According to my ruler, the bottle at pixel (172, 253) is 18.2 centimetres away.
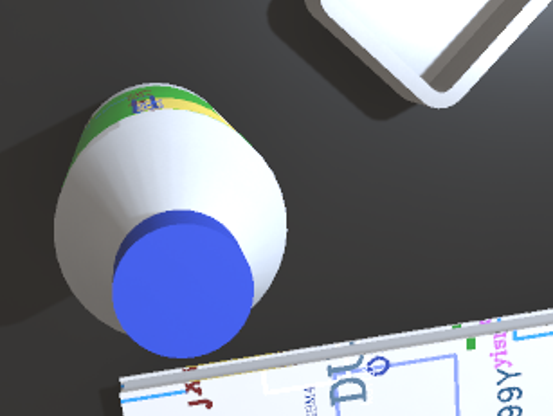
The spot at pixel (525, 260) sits 39.8 centimetres from the camera.
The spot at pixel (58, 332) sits 36.4 centimetres from the camera.
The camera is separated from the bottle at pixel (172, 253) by 18.2 centimetres.
